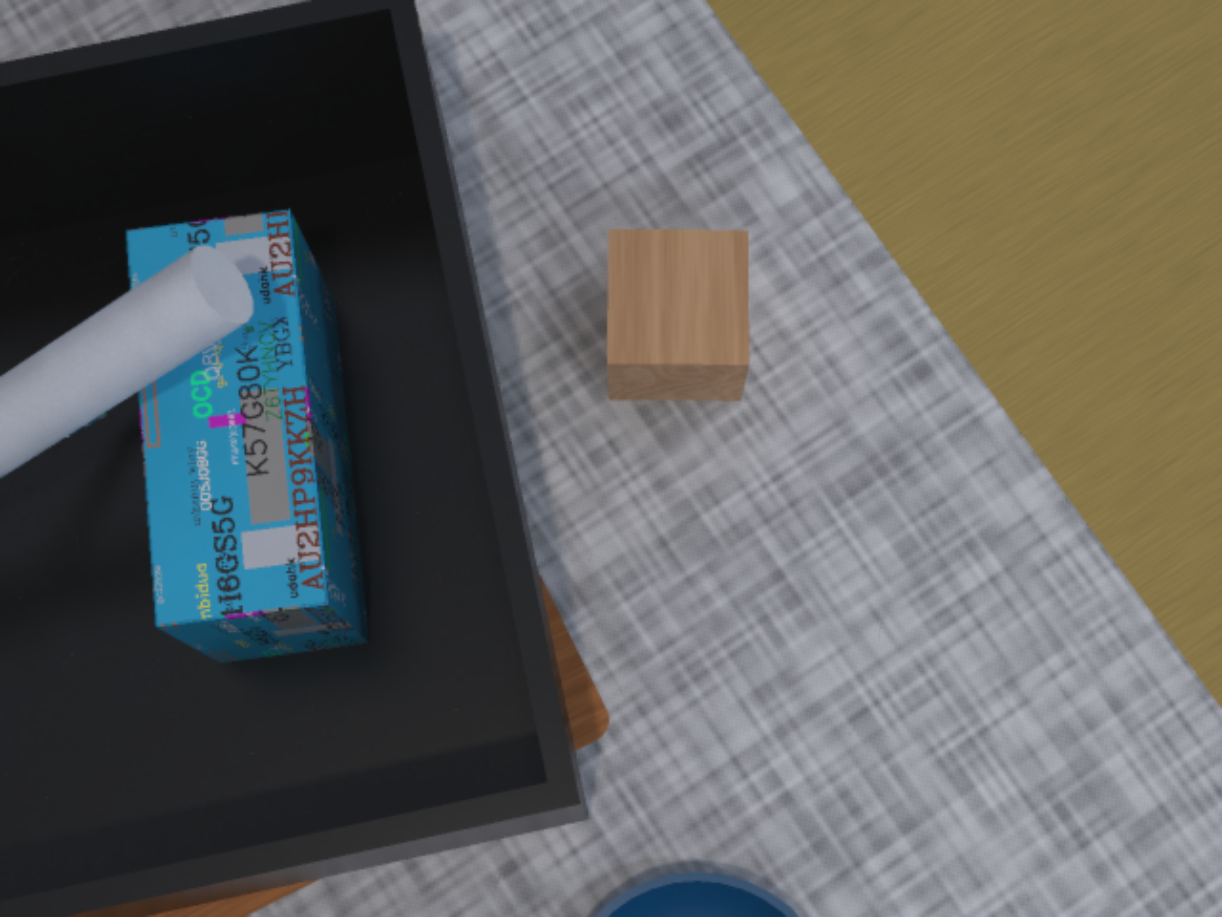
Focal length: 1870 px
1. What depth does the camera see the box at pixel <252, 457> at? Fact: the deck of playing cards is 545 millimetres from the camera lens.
I'd estimate 578 millimetres.
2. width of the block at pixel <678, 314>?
Just about 47 millimetres.
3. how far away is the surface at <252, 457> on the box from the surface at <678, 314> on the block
approx 154 millimetres
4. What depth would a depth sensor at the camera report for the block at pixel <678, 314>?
Approximately 638 millimetres.
